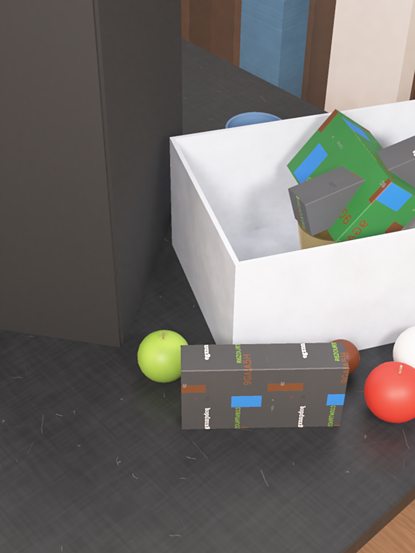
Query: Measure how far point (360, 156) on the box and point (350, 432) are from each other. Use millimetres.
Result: 320
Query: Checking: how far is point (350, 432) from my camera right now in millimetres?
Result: 948
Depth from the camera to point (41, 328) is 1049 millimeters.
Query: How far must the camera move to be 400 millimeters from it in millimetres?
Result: 649
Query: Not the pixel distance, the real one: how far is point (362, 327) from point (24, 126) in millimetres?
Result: 447
